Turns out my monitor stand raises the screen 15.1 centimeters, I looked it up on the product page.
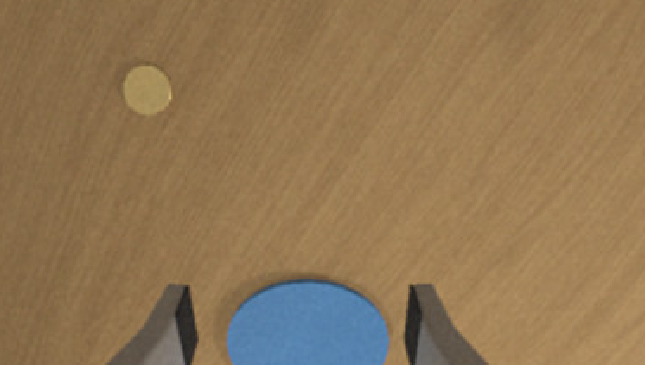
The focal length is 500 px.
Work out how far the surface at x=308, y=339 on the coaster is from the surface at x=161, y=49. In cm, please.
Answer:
16.4 centimeters
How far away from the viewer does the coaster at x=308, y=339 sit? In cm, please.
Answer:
25.6 centimeters
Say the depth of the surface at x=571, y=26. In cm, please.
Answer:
19.8 centimeters
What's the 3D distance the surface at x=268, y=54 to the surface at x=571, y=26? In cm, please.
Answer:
13.7 centimeters
